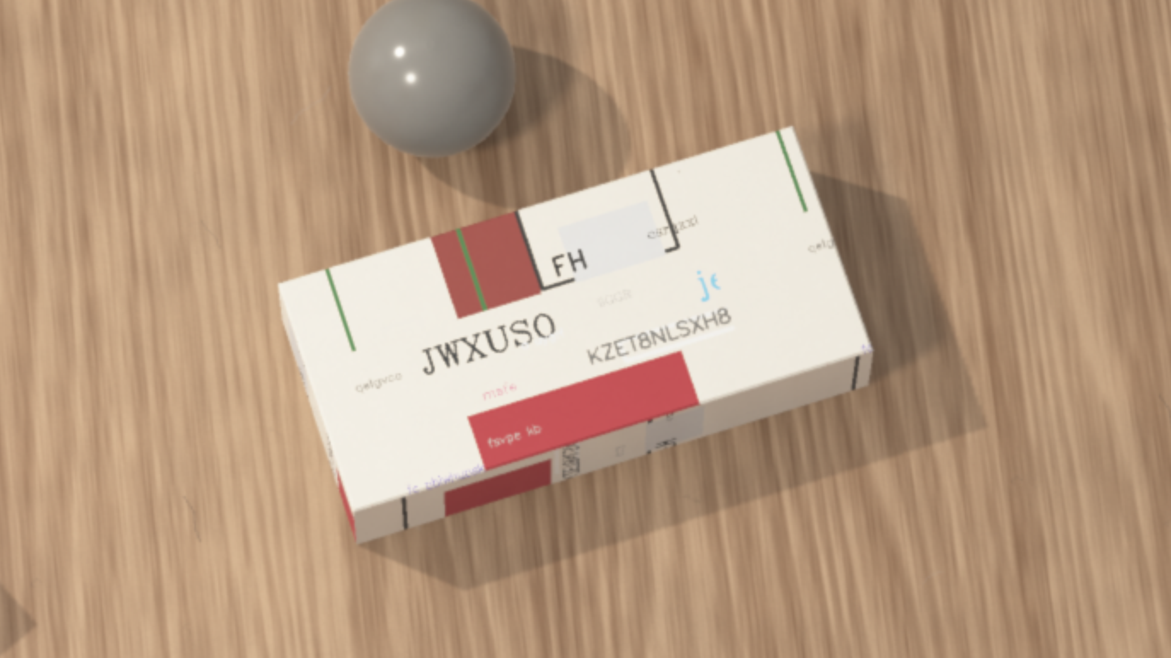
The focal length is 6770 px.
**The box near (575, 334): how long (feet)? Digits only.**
0.6

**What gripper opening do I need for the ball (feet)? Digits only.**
0.2

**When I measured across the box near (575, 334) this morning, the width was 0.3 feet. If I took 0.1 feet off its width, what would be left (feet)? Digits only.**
0.2

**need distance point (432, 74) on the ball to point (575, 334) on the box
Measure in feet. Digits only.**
0.3

